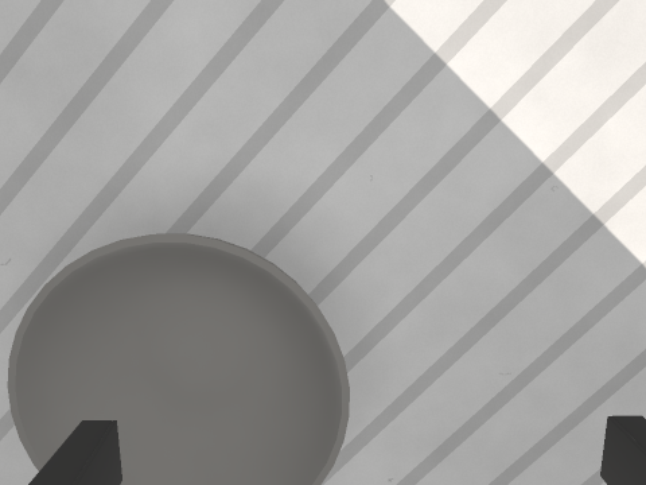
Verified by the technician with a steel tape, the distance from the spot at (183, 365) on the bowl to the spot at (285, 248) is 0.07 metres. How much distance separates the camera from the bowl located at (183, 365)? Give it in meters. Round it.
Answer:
0.25 metres
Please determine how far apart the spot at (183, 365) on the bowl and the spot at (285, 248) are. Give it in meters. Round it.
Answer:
0.07 metres
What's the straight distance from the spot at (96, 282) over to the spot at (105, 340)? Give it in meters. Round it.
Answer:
0.03 metres
